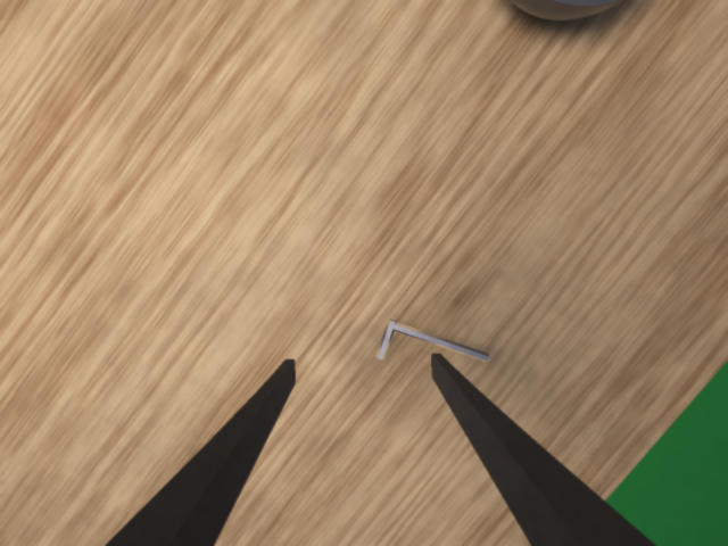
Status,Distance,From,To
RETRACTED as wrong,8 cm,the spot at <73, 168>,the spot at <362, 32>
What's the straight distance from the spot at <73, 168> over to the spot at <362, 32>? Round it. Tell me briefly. Looks like 21 cm.
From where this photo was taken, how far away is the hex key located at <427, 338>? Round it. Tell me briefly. Maybe 18 cm.
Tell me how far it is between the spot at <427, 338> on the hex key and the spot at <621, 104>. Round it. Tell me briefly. Roughly 19 cm.
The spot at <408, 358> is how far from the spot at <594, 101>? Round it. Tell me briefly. The distance is about 20 cm.
